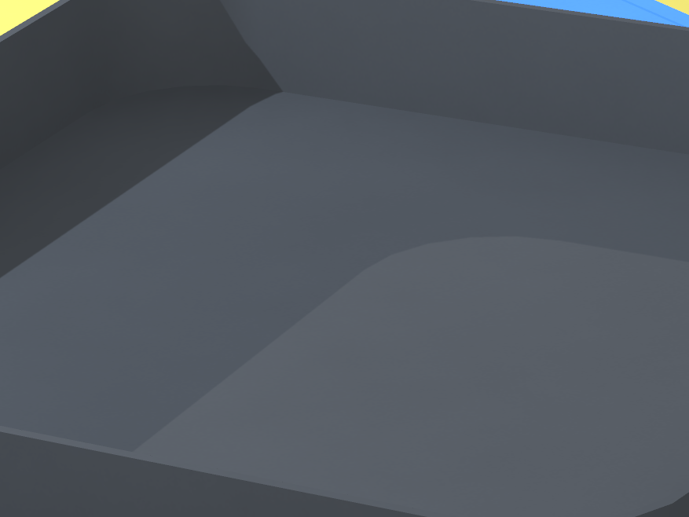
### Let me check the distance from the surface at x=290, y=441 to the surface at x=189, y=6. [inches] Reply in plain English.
Somewhere around 7.4 in.

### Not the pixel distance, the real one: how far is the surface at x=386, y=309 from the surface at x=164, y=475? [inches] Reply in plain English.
About 5.3 in, straight-line.

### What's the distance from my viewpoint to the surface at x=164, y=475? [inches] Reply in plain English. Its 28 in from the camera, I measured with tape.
From what you told me, 28 in.

